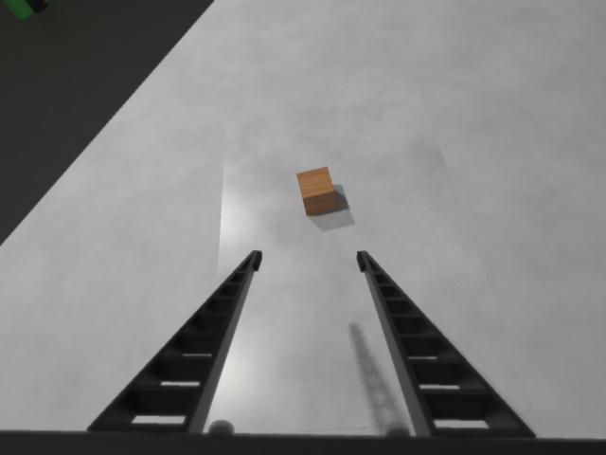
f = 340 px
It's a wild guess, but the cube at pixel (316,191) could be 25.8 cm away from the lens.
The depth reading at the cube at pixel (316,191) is 28.8 cm.
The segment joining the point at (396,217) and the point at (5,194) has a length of 197.6 cm.
